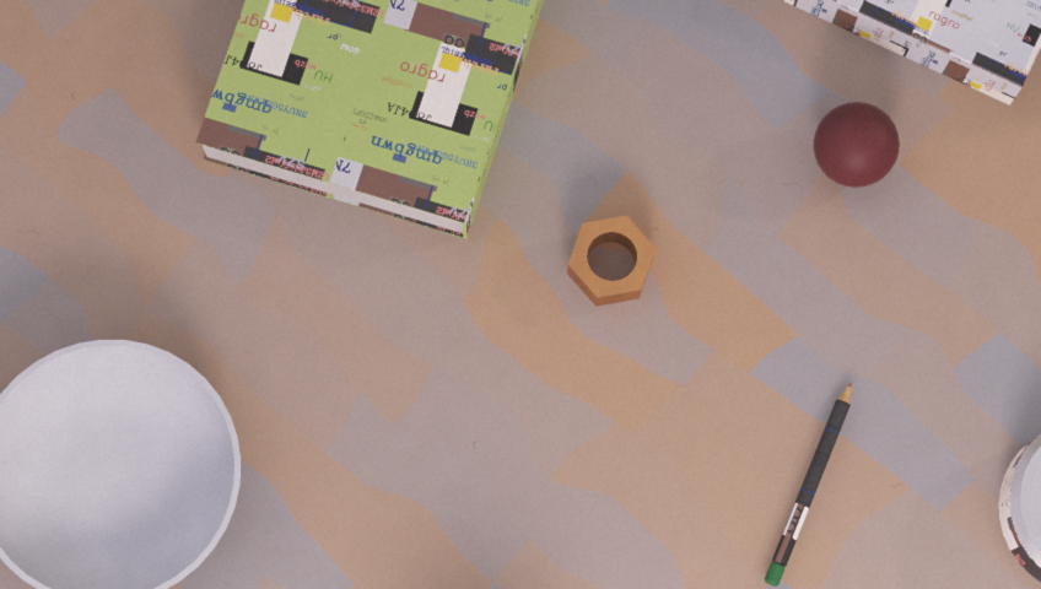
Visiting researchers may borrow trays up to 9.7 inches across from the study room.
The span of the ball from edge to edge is 1.7 inches.
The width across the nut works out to 1.5 inches.
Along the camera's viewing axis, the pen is 45.4 inches out.
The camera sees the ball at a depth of 45.6 inches.
